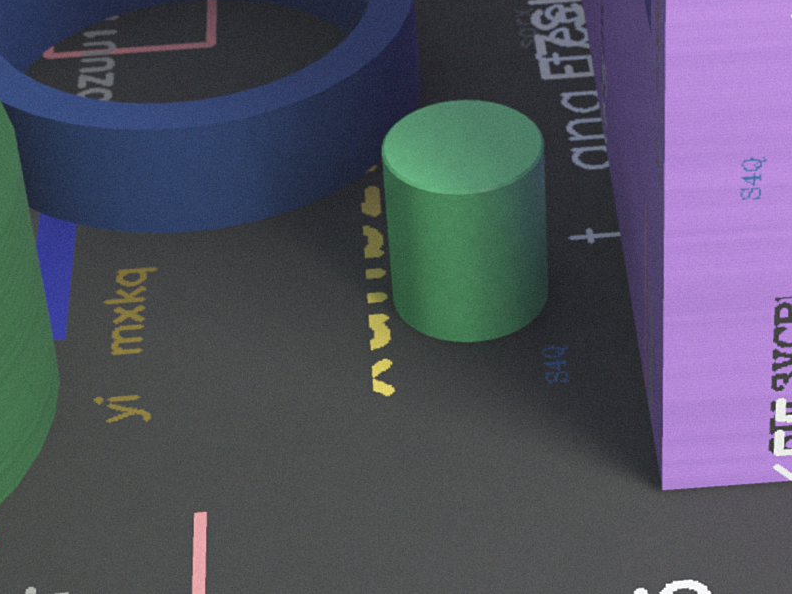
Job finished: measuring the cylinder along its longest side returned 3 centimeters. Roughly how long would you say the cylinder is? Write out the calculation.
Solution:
Physical span ~ 3.0 cm (your figure)
Answer: 3.0 cm
